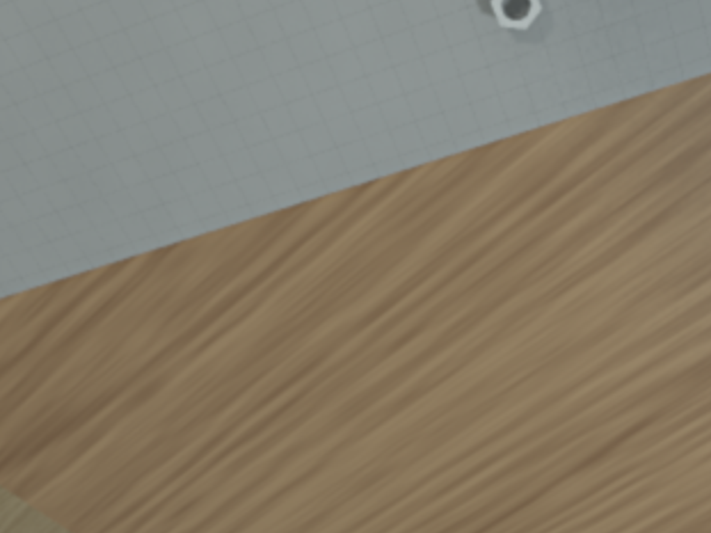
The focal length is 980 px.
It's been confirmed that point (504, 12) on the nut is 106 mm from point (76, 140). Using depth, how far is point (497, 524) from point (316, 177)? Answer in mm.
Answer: 123 mm
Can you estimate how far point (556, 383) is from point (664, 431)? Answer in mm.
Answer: 35 mm
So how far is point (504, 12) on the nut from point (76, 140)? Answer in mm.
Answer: 106 mm
